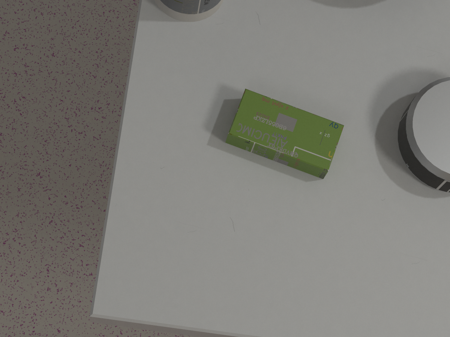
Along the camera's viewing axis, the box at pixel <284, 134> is 86.6 cm out.
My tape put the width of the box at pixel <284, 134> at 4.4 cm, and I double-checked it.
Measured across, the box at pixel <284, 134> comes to 4.4 cm.
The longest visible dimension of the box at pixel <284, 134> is 8 cm.
